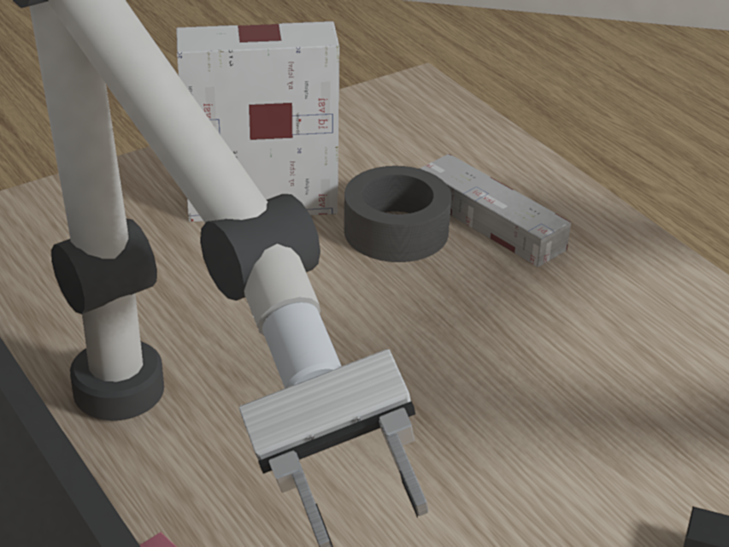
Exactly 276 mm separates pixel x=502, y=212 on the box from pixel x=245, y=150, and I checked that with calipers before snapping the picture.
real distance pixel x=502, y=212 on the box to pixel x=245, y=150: 276 mm.
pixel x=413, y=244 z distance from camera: 1395 mm.
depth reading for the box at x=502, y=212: 1417 mm.
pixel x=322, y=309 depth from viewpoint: 1340 mm.
